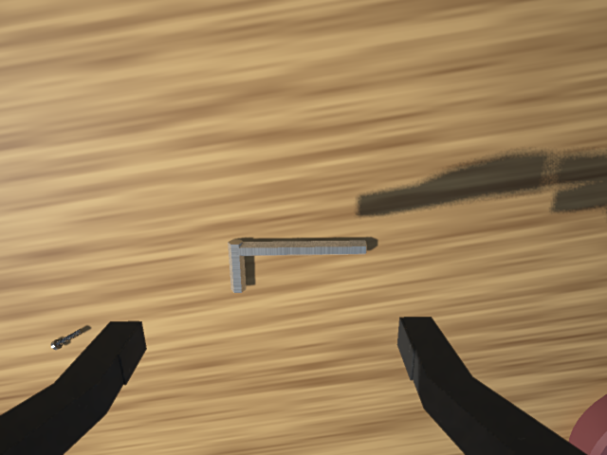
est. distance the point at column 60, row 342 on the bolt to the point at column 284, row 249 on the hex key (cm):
13.6
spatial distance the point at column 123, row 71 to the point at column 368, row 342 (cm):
18.7
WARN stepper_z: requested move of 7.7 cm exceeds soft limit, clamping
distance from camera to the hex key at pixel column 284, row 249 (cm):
20.2
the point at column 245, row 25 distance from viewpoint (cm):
17.3
